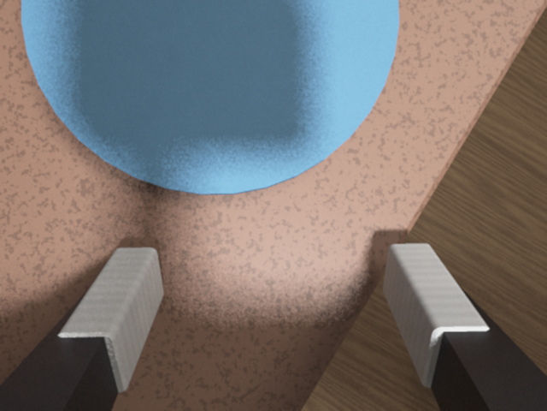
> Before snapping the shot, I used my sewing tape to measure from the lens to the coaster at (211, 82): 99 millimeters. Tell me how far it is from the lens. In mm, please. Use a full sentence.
The camera sees the coaster at (211, 82) at a depth of 99 millimeters.
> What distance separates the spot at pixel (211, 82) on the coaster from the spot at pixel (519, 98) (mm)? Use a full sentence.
Taking depth into account, the spot at pixel (211, 82) on the coaster and the spot at pixel (519, 98) are 1144 millimeters apart.
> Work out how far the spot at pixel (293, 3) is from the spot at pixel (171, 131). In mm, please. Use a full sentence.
The straight-line distance between the spot at pixel (293, 3) and the spot at pixel (171, 131) is 46 millimeters.
